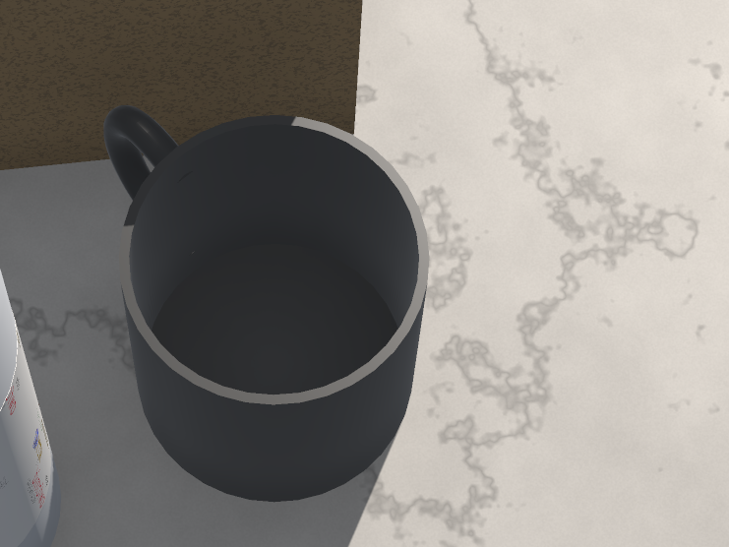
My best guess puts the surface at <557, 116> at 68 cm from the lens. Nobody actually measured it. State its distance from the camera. 89.7 cm
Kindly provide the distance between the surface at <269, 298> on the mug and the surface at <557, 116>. 12 cm
